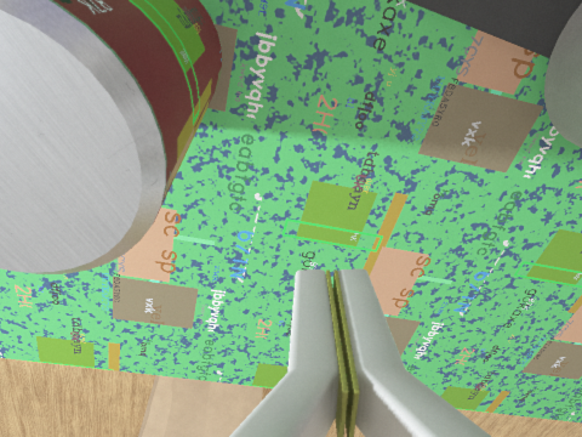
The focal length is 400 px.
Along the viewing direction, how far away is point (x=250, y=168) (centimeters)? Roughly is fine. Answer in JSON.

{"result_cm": 21}

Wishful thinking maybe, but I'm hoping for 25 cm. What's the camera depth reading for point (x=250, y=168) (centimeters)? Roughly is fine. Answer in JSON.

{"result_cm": 21}

